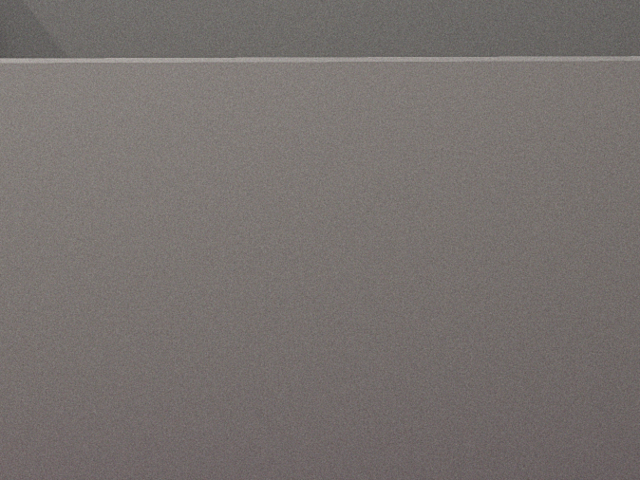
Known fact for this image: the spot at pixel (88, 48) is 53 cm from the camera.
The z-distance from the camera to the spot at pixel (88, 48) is 53 cm.
